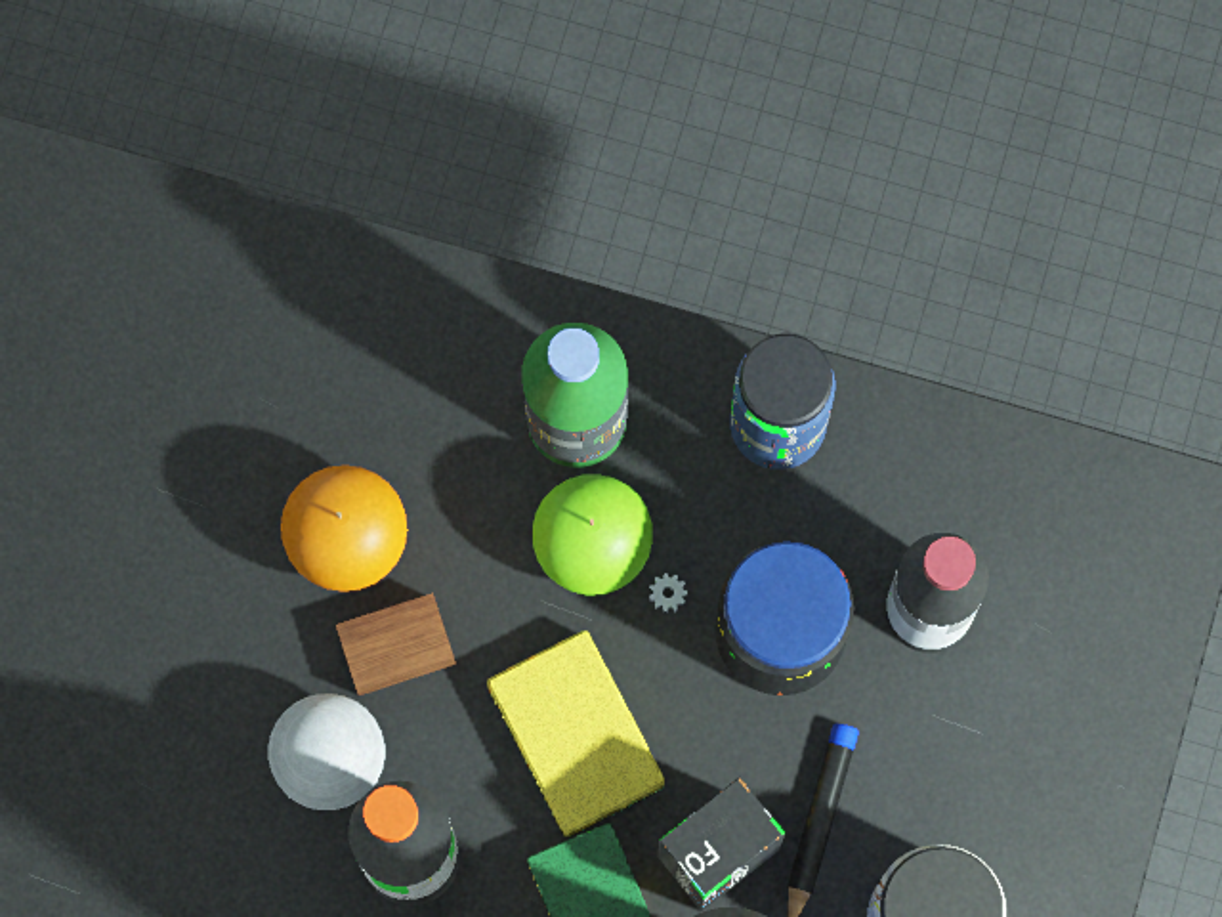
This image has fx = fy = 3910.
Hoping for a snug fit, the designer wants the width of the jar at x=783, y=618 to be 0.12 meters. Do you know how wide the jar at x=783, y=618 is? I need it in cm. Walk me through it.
Depth ≈ 237.0 cm
Edge pixels: (716, 618), (852, 618)
Span in the image = 852 - 716 = 136 px
Physical span = depth · span in the image / focal length = 237.0 · 136 / 3910 = 8.2 cm
